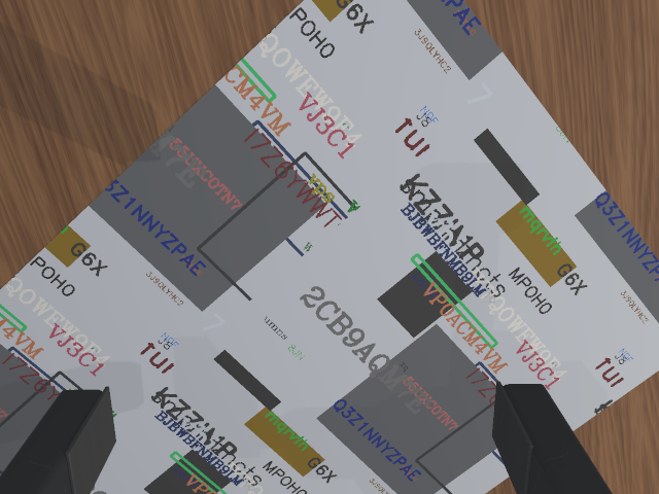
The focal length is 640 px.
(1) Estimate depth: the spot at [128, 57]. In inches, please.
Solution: 8.7
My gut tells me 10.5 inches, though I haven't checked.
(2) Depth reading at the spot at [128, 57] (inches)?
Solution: 8.7
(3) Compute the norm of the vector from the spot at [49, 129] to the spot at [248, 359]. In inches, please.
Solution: 4.6
